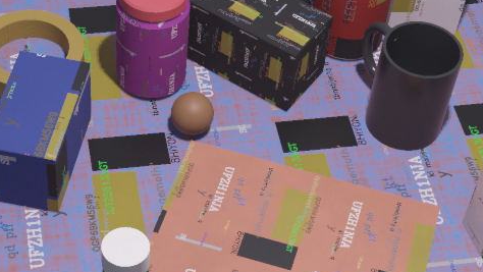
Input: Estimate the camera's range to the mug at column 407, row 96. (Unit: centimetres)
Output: Around 104.9 cm.
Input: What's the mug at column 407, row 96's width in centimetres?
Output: Around 7.3 cm.
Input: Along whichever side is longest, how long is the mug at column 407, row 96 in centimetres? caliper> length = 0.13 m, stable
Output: 13 cm.
